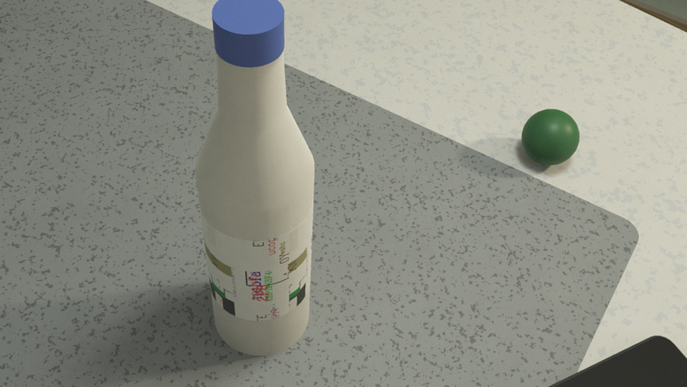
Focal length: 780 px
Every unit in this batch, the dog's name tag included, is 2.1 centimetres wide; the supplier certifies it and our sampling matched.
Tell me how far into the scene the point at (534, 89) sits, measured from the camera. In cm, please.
65.7 cm
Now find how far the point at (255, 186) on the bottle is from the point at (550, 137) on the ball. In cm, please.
28.2 cm
